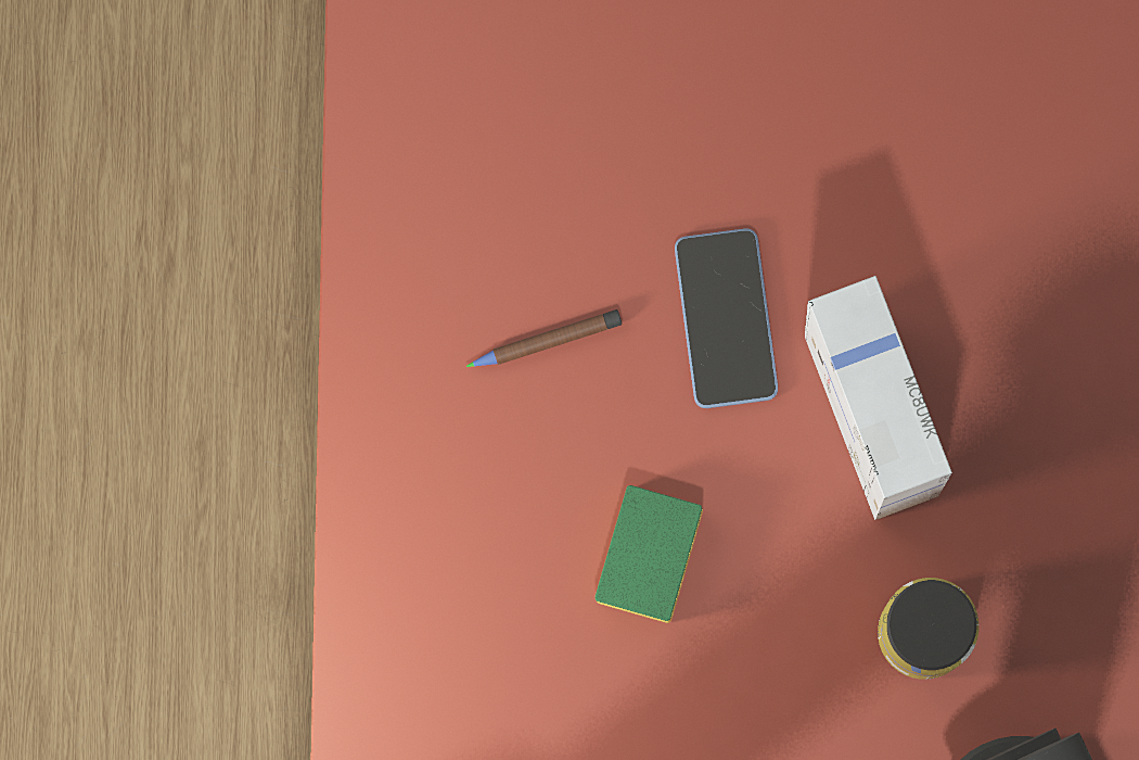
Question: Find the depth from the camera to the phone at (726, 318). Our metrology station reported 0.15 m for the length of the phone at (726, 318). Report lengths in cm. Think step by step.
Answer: Physical span ~ 15.0 cm (given)
Edges: (714, 232), (737, 404)
Apparent span = sqrt((737 - 714)**2 + (404 - 232)**2) = 174 px
Focal length ~ 3250 px
Distance = focal length * physical span / apparent span = 3250 * 15.0 / 174 = 280.2 cm
